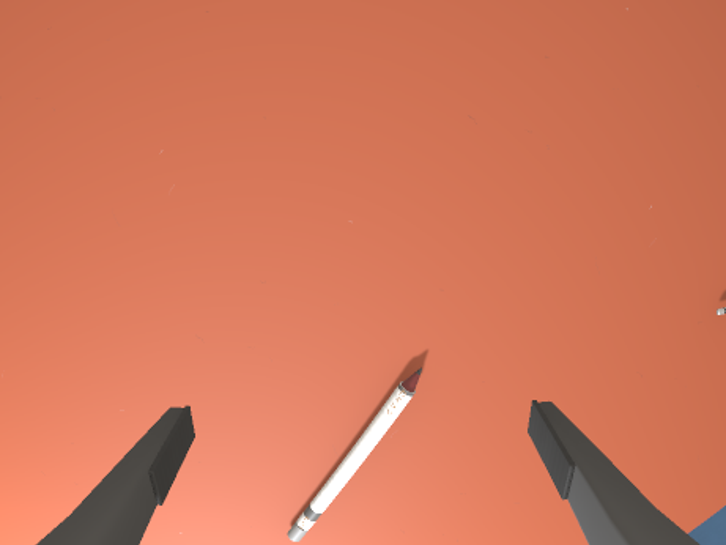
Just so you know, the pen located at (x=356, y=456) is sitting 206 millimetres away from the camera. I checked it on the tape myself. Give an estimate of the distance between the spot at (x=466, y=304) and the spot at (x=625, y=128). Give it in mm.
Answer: 90 millimetres.
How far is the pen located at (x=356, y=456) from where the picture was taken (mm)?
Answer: 206 millimetres.
